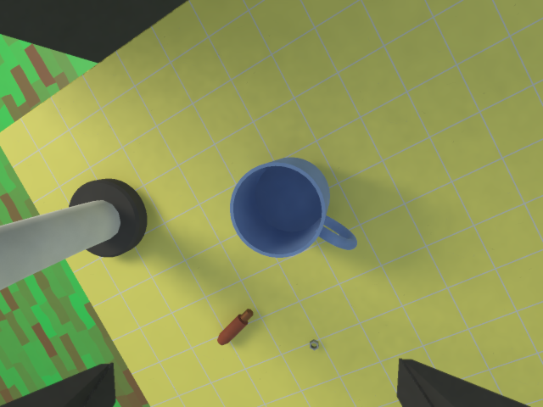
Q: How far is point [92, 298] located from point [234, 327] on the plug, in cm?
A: 18.7 cm
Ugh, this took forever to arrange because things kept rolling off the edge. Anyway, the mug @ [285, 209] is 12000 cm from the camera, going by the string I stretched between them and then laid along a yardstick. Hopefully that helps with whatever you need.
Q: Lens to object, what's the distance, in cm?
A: About 40.9 cm, going by the photo. Is 12000 cm a typo?
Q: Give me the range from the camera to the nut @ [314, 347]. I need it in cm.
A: 43.1 cm
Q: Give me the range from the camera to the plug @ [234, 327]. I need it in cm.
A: 43.1 cm
